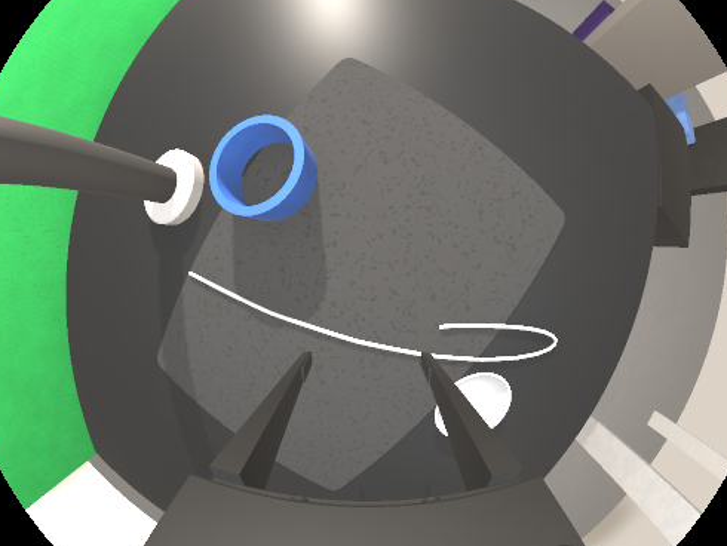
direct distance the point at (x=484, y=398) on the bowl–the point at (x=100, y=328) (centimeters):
59.7
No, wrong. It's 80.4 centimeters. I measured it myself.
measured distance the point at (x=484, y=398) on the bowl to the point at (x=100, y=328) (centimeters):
80.4
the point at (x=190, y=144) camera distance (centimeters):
32.4
